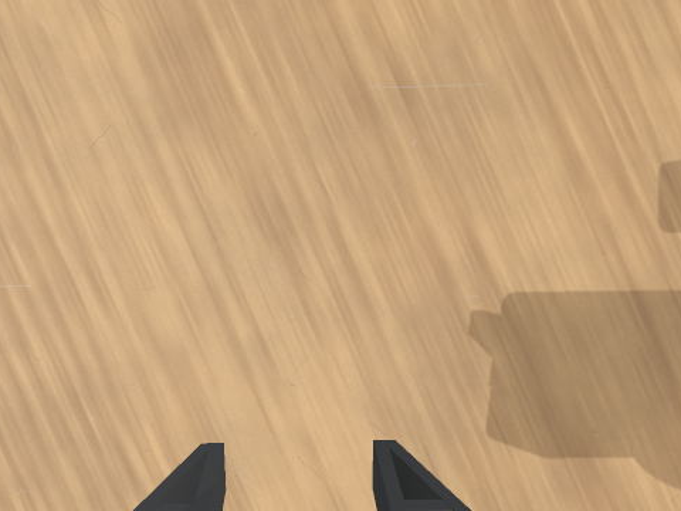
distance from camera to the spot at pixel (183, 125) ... 24.4 cm
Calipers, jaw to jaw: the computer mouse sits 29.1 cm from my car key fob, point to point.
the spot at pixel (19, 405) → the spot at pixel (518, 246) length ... 22.1 cm
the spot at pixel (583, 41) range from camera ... 25.2 cm
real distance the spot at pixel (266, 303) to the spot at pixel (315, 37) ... 11.3 cm
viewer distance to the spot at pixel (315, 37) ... 24.6 cm
